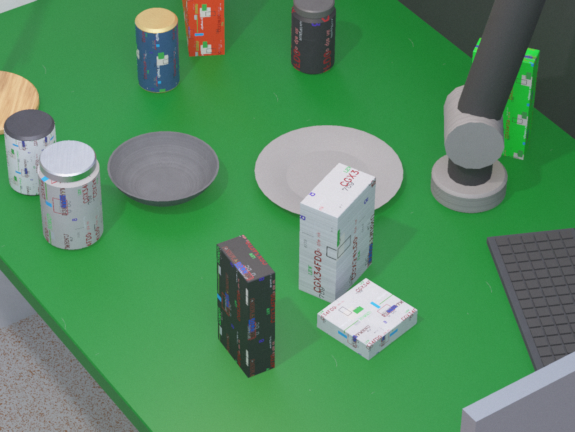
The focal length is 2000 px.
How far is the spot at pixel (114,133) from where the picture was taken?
~10.1 feet

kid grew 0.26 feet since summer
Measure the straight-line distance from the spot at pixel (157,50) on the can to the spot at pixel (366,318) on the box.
~2 feet

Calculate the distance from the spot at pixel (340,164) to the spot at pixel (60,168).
~1.3 feet

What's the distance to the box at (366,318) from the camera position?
~8.9 feet

